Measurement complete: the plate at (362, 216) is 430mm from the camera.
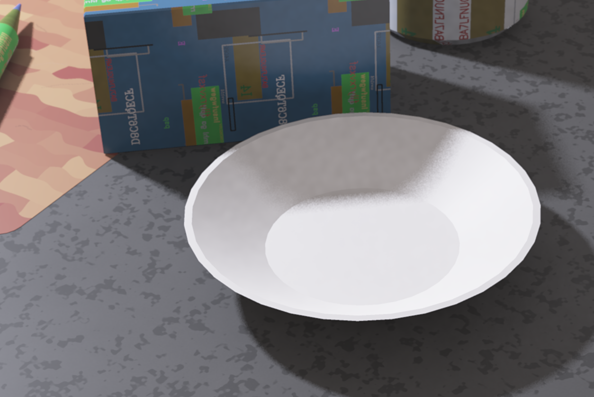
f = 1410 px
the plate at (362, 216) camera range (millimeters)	430
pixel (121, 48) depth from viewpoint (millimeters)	448
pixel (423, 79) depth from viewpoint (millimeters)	501
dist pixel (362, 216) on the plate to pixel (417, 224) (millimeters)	17
